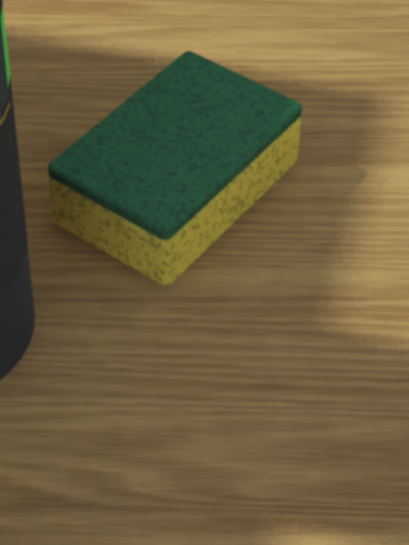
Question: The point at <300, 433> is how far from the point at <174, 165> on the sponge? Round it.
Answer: 11 cm

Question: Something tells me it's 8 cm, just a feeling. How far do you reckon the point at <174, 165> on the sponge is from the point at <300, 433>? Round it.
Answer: 11 cm

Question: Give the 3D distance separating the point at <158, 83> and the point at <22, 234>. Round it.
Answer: 11 cm

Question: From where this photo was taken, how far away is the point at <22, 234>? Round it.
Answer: 46 cm

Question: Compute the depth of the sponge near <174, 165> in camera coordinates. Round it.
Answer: 52 cm

